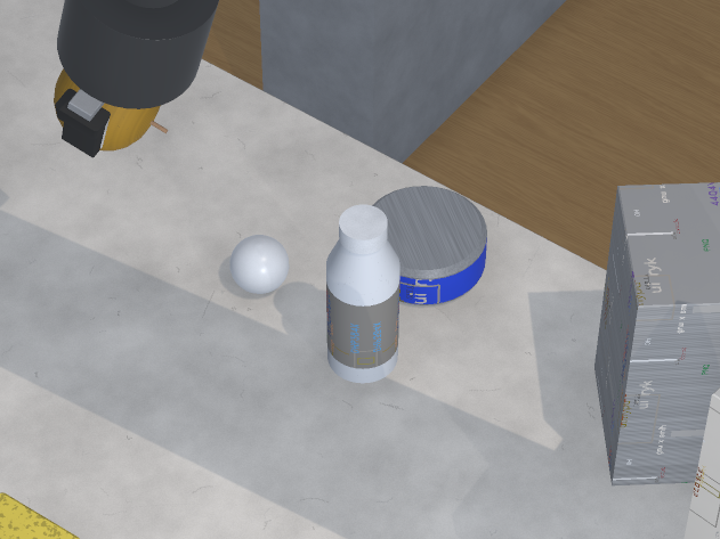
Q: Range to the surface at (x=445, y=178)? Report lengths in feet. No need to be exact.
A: 9 ft
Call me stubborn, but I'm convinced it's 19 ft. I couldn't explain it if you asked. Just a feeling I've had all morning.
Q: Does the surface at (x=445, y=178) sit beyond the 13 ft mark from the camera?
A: no
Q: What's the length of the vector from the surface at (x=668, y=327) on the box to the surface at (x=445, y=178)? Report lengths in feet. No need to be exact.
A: 5 ft
